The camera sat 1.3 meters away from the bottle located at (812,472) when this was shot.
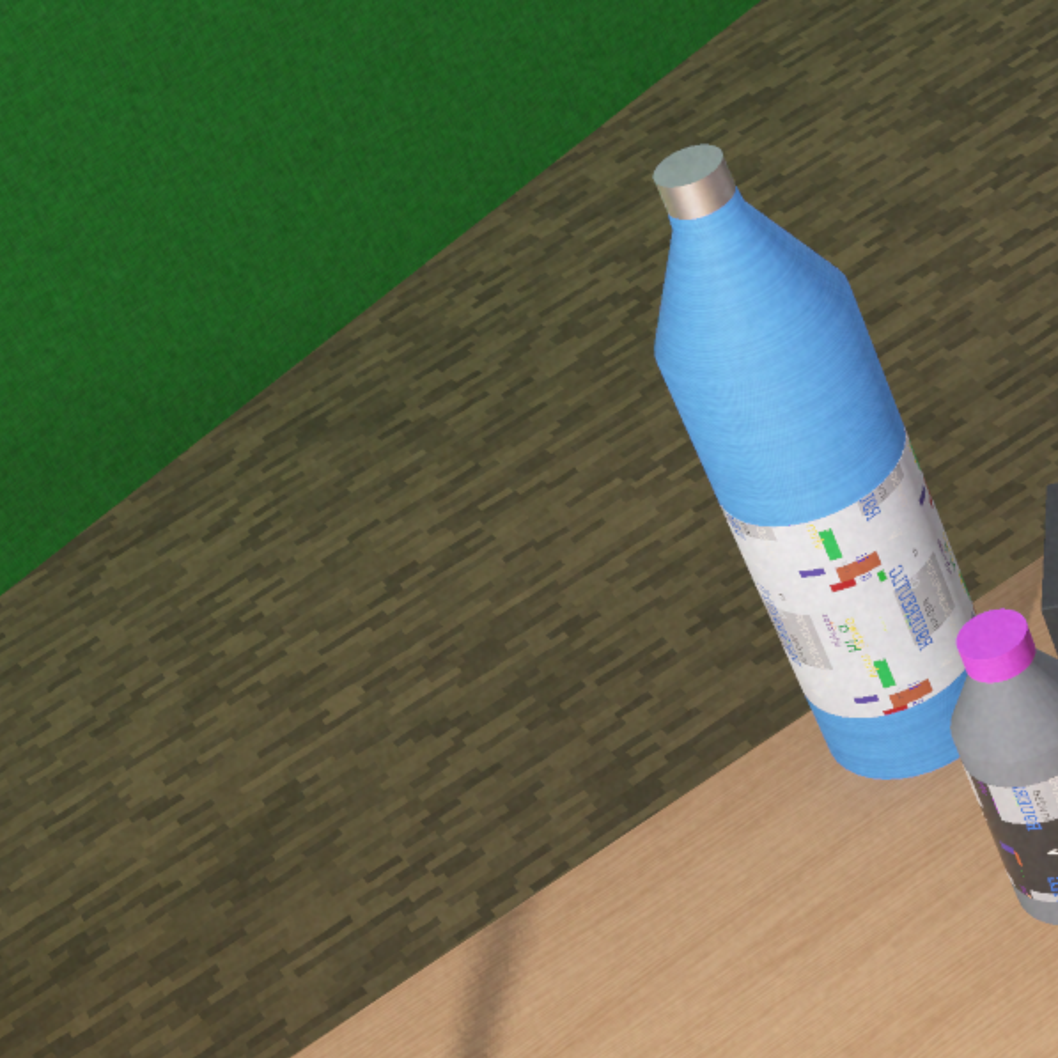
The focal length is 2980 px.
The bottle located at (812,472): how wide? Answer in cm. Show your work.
Depth = 130.0 cm (given)
Opposite edges: (718, 495), (900, 422)
Apparent size = √((900 - 718)² + (495 - 422)²) = 196 px
Physical size = depth × apparent size / focal length = 130.0 × 196 / 2980 = 8.6 cm
